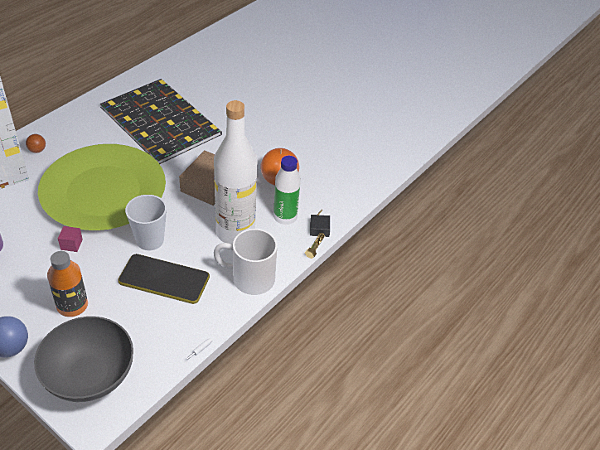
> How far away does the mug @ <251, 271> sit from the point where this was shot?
127.1cm
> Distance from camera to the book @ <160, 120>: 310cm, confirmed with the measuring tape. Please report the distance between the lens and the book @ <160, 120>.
310cm
